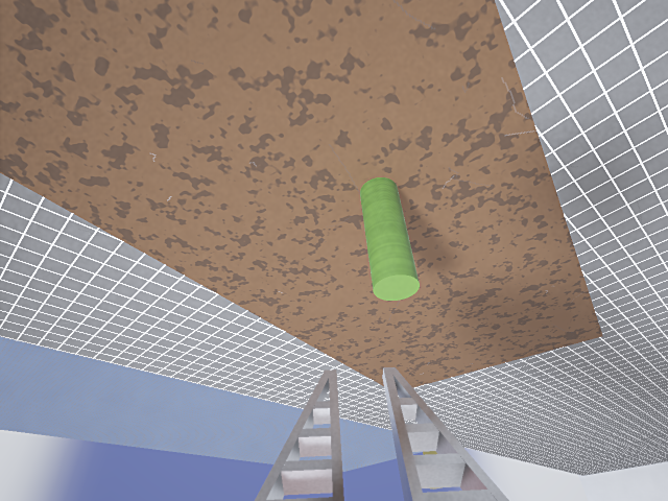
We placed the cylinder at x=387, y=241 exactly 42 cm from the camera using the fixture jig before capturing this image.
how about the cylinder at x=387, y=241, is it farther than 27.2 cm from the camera Yes
